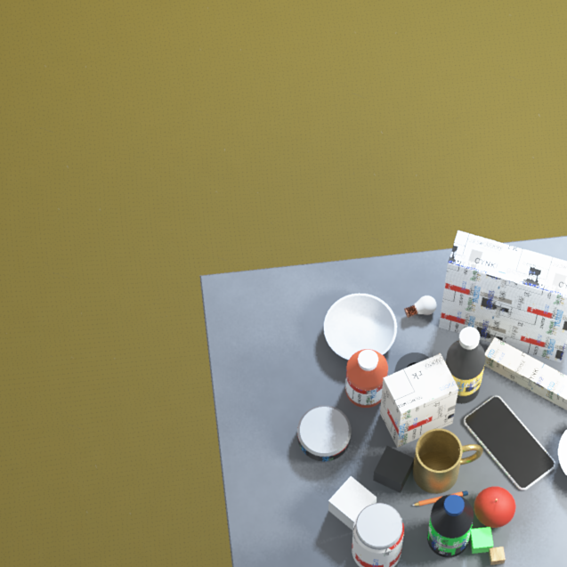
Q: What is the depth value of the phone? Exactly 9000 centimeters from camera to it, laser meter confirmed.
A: Roughly 445 centimeters. The 9000 centimeters figure must have the wrong number or unit.
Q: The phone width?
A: Roughly 7 centimeters
